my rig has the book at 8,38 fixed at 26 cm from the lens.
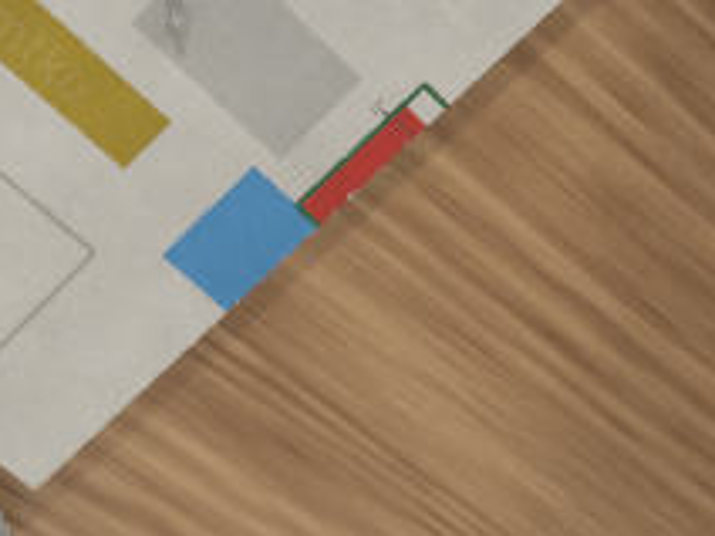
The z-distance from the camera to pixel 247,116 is 27.3 cm.
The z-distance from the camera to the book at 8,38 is 26 cm.
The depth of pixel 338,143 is 27.8 cm.
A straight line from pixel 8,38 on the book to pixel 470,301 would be 10.5 cm long.
